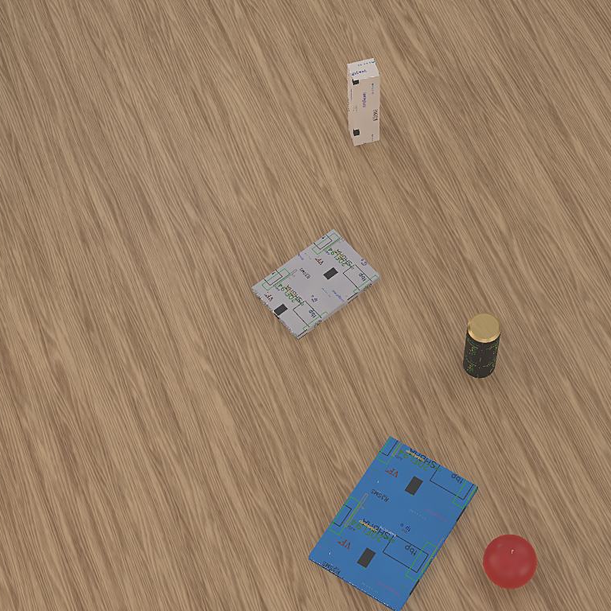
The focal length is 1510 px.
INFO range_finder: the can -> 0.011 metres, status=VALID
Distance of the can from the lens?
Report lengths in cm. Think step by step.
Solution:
0.011 metres can't be right, so I'll go by the picture.
Physical size ≈ 5.0 cm
Opposite edges: (465, 343), (497, 347)
Apparent size = √((497 − 465)² + (347 − 343)²) = 32 px
Distance from the camera = focal length × physical size ÷ apparent size = 1510 × 5.0 ÷ 32 = 235.9 cm
